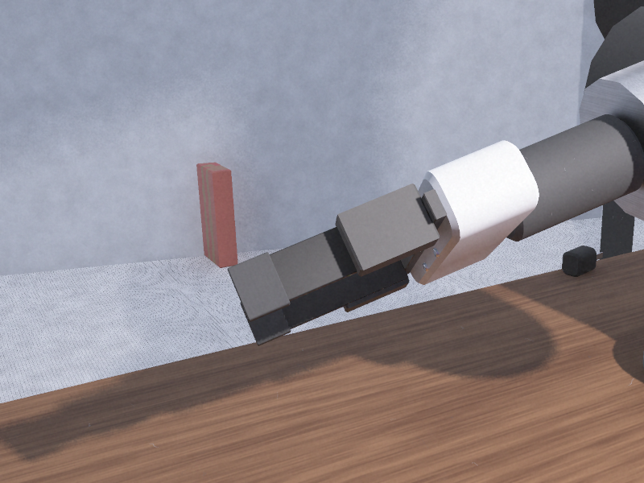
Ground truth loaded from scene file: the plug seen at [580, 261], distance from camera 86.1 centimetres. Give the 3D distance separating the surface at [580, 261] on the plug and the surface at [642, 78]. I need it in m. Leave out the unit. 0.462
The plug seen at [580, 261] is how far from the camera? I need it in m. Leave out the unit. 0.861
